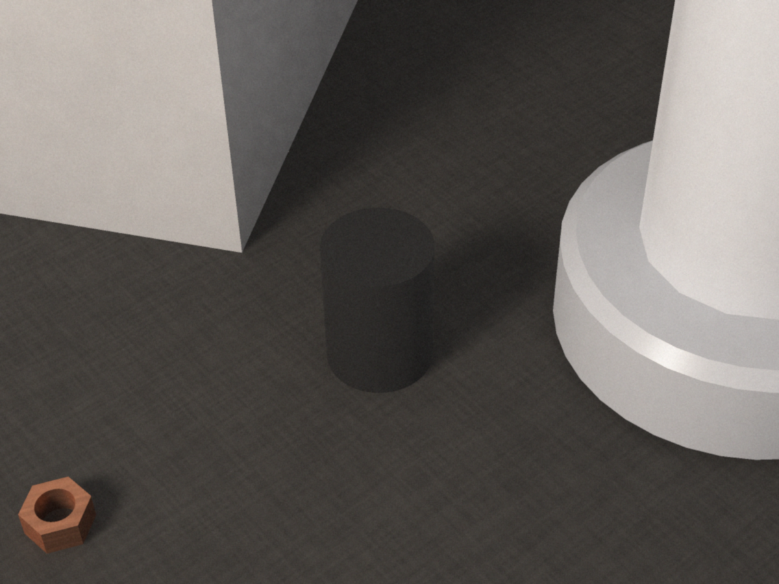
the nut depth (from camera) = 360 mm.
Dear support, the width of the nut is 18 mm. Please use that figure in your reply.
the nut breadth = 18 mm.
